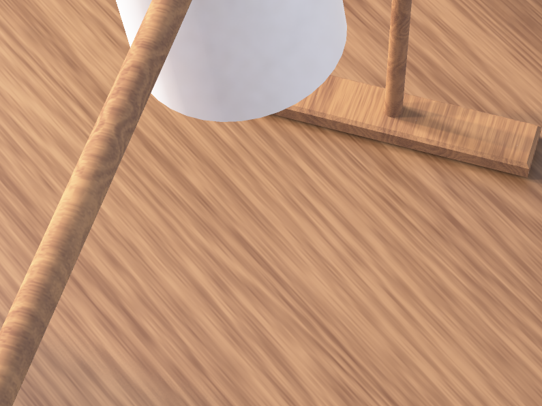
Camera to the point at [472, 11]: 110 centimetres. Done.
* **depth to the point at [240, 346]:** 97 centimetres.
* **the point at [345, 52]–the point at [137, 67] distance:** 59 centimetres.
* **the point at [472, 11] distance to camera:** 110 centimetres.
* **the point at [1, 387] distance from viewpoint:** 45 centimetres.
